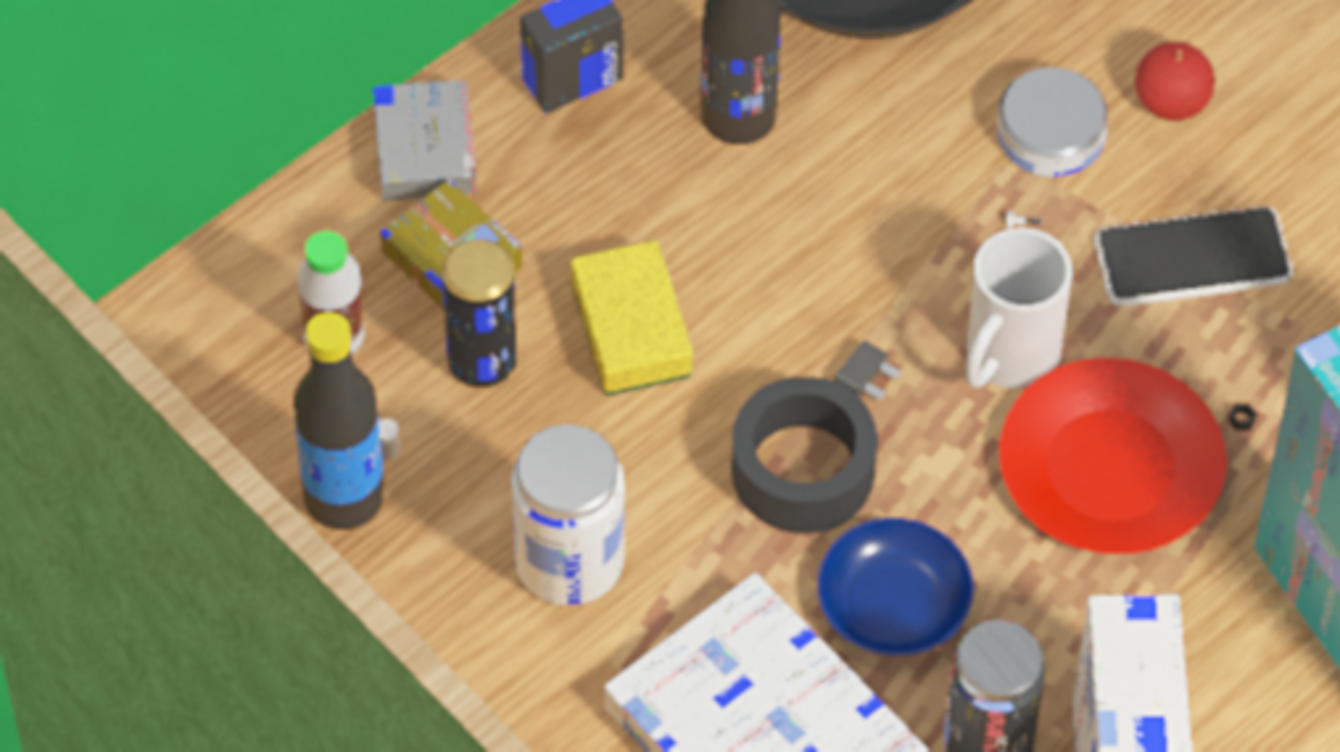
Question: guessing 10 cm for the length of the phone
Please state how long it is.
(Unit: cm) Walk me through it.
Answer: Distance ≈ 387.5 cm
Opposite edges: (1101, 268), (1284, 243)
Span in the image = √((1284 − 1101)² + (268 − 243)²) = 185 px
Focal length ≈ 5070 px
Actual span = distance × span in the image / focal length = 387.5 × 185 / 5070 = 14.1 cm
